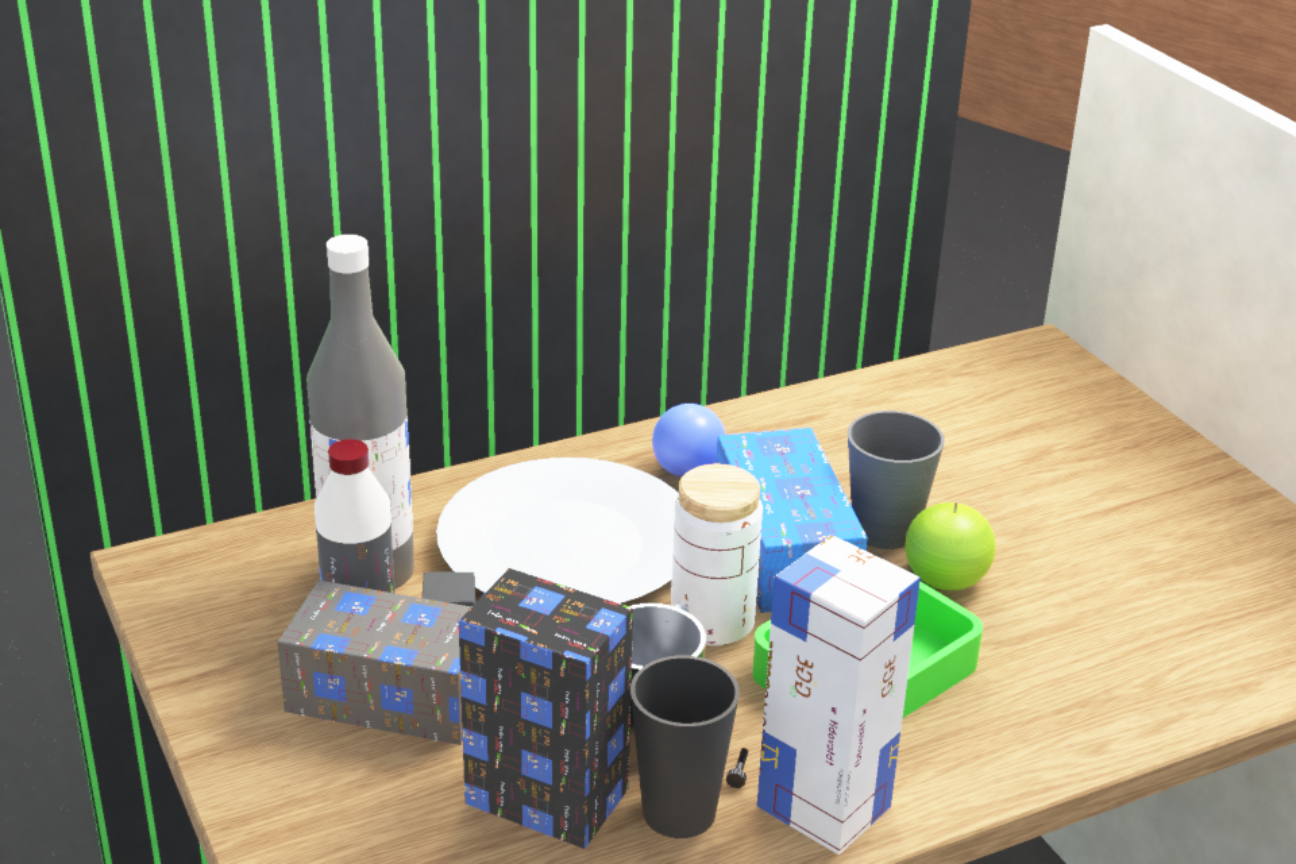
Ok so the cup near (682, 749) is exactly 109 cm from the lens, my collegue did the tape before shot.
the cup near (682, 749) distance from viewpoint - 109 cm.
